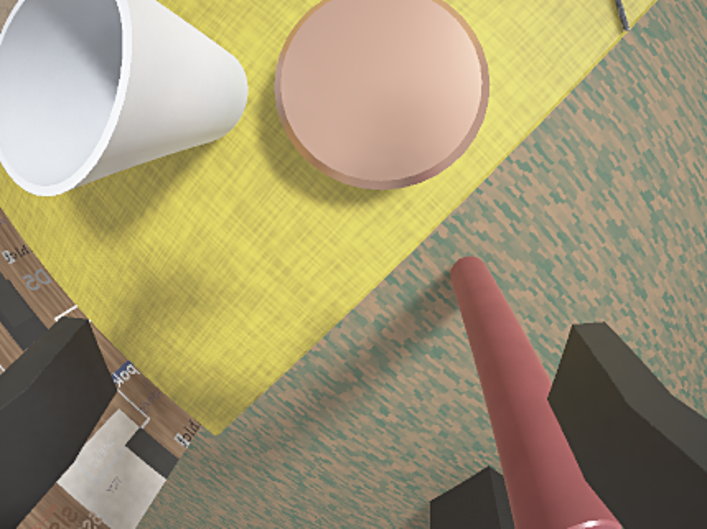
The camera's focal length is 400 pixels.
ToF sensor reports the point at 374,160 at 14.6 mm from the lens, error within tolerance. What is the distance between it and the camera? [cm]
About 14.6cm, going by the photo. Is 14.6 mm a typo?

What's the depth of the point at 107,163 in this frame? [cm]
It's roughly 9.5cm from the lens.

